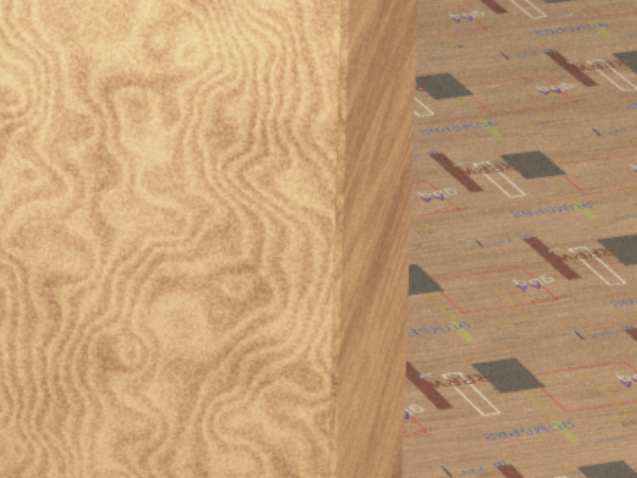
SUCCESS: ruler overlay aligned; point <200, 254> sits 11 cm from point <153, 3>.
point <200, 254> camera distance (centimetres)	201
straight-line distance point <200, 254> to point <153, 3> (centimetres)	11
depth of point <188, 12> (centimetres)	197
